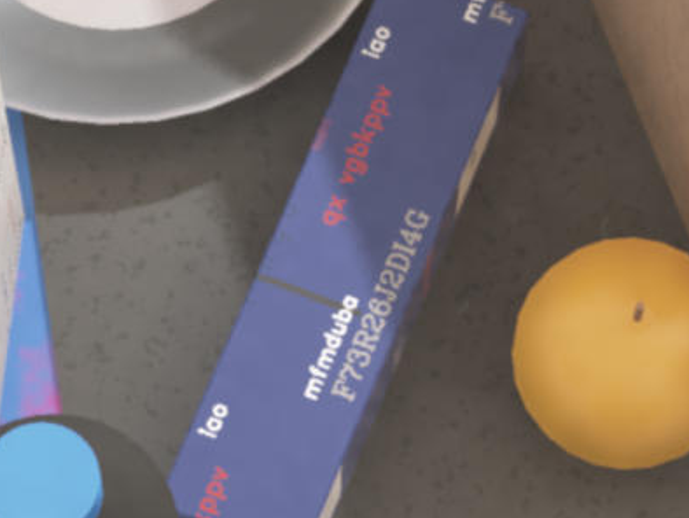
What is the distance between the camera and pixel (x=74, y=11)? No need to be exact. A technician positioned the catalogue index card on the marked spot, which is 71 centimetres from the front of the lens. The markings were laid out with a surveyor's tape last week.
About 118 centimetres
